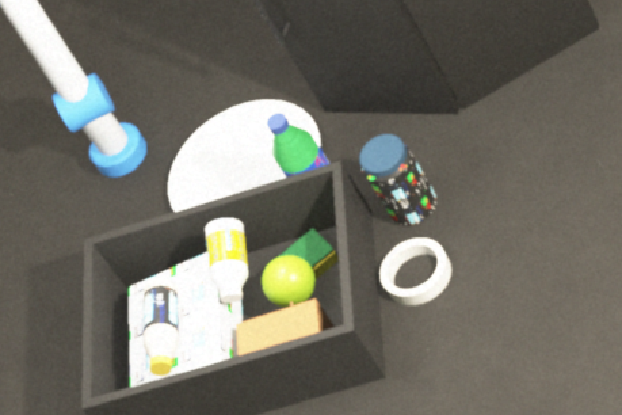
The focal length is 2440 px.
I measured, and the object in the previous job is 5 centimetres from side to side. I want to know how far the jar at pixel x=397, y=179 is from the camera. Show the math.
True size ≈ 7.0 cm
Endpoints: (375, 192), (418, 167)
Size in pixels = √((418 - 375)² + (192 - 167)²) = 50 px
Distance = focal length · true size / size in pixels = 2440 · 7.0 / 50 = 341.6 cm
